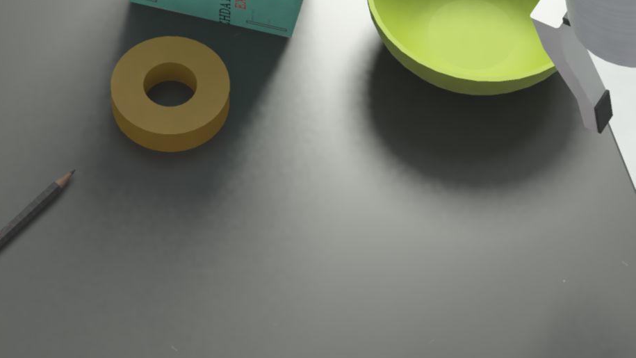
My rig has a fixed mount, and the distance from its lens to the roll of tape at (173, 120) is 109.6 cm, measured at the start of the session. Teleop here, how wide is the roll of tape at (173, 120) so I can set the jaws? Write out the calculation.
Distance from the camera ≈ 109.6 cm (from the question)
Edges: (111, 93), (229, 93)
Span in the image = 229 − 111 = 118 px
Focal length ≈ 1860 px
True span = distance from the camera × span in the image ÷ focal length = 109.6 × 118 ÷ 1860 = 7.0 cm
